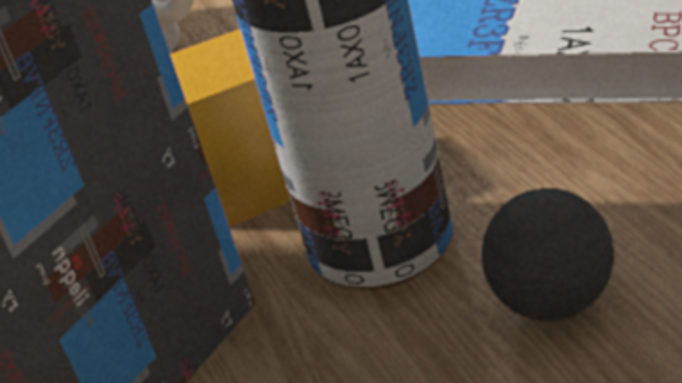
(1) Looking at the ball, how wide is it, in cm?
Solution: 4.1
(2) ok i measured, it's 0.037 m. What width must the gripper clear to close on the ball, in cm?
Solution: 3.7
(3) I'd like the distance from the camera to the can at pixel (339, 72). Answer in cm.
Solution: 32.3
